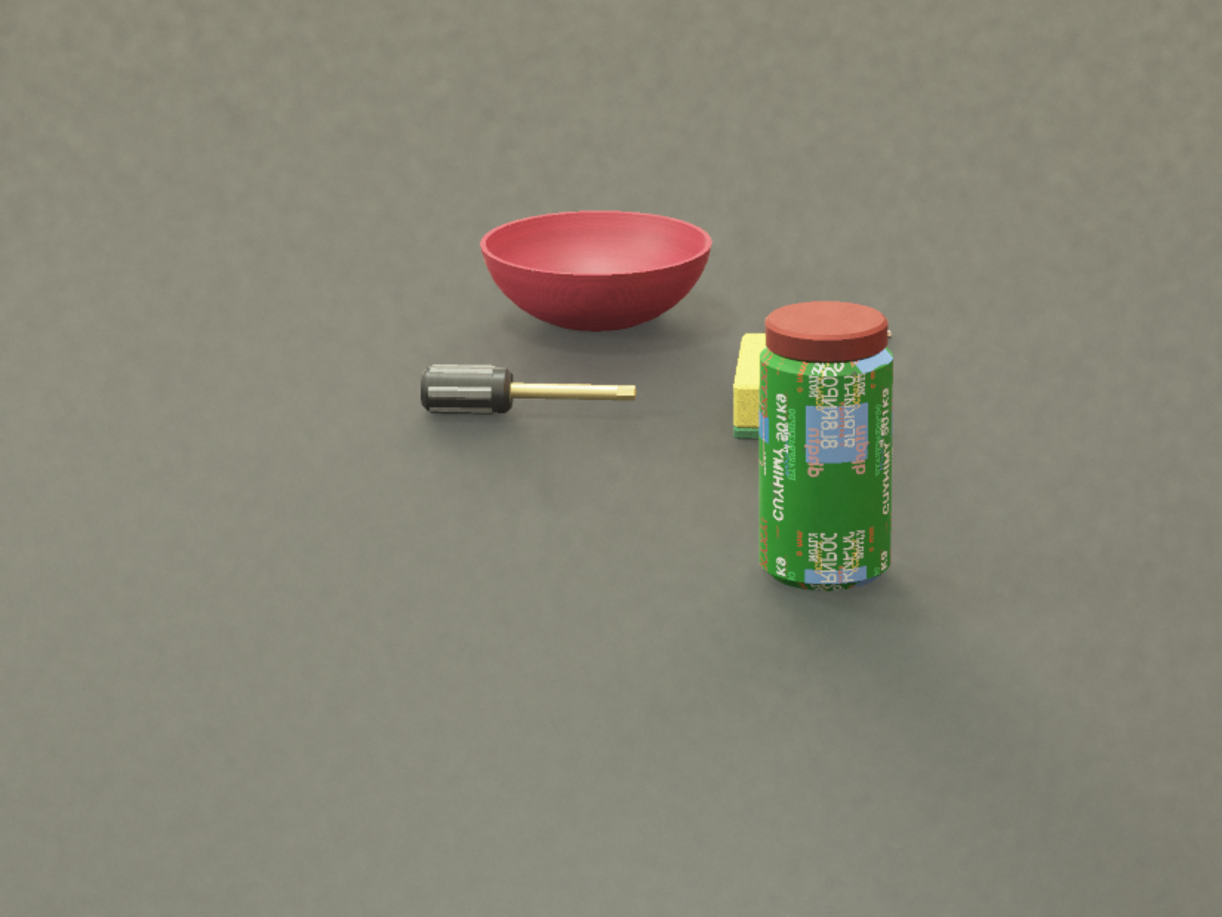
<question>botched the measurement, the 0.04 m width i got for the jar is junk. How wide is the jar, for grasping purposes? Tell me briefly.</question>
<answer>The span of the jar from edge to edge is 0.07 m.</answer>
